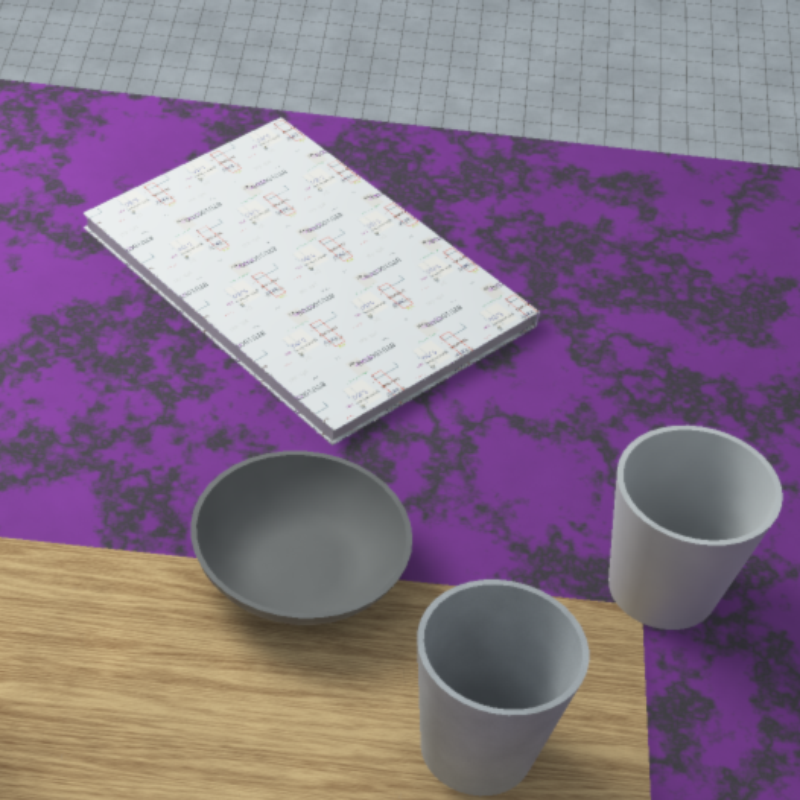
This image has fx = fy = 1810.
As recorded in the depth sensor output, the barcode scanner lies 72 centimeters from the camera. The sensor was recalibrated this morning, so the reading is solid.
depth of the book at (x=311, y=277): 109 centimeters
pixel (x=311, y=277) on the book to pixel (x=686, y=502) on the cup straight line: 27.4 centimeters
